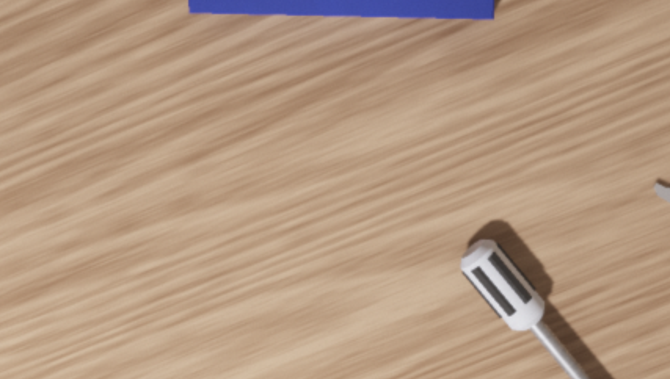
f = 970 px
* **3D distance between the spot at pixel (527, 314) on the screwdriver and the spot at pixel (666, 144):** 9.1cm
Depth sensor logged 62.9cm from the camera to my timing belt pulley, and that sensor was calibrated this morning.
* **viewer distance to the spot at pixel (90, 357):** 44.4cm
